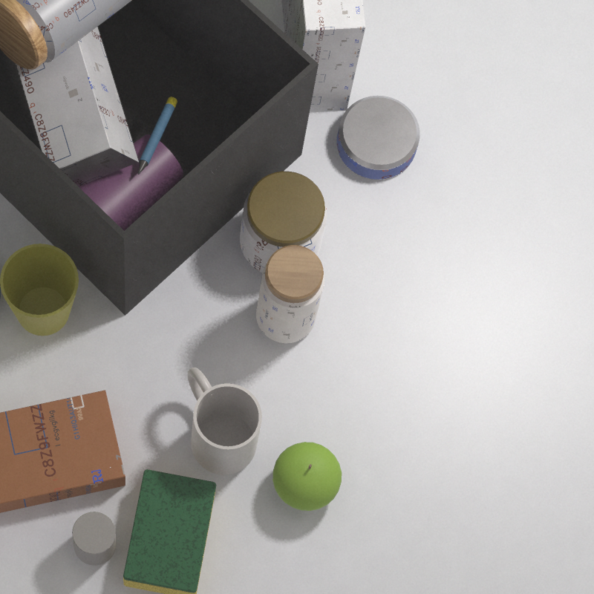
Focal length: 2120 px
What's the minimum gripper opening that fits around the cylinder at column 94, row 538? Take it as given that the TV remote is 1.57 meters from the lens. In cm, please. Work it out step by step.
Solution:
Depth ≈ 206.2 cm
Opposite edges: (73, 538), (115, 538)
Span in the image = 115 − 73 = 42 px
Real span = depth × span in the image ÷ focal length = 206.2 × 42 ÷ 2120 = 4.1 cm
